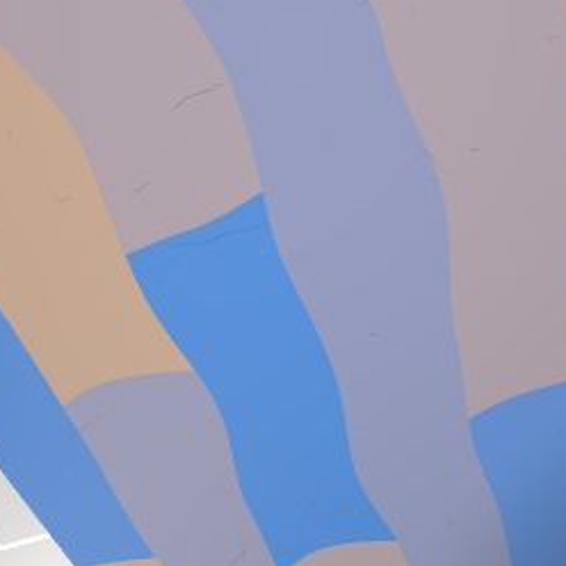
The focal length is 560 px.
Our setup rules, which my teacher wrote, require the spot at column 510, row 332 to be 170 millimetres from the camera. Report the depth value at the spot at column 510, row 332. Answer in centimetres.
Around 14.9 centimeters.
